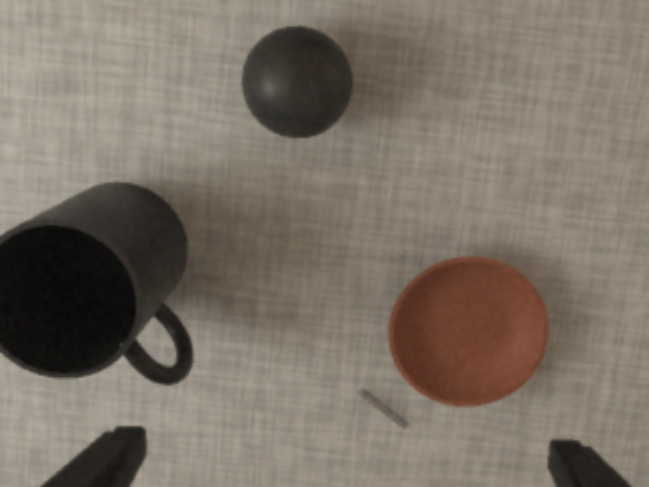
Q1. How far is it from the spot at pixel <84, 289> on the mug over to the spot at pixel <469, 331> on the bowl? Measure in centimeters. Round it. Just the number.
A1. 24

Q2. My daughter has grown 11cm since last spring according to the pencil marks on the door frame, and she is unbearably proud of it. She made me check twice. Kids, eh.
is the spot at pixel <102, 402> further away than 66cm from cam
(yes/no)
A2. no

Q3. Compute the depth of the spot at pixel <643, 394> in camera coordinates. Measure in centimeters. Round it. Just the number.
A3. 45

